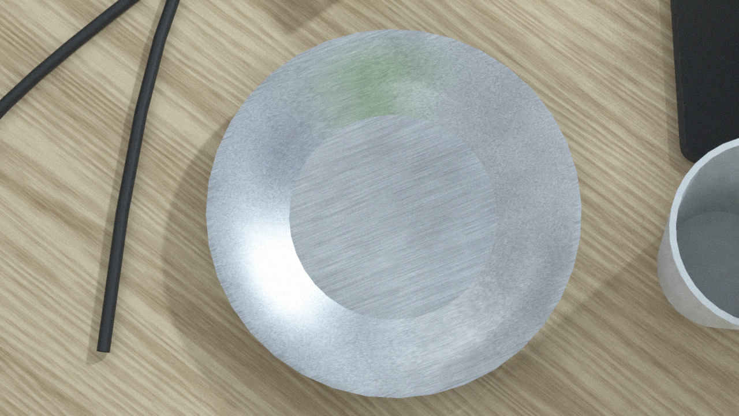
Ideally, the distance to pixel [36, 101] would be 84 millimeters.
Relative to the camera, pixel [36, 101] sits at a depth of 766 millimeters.
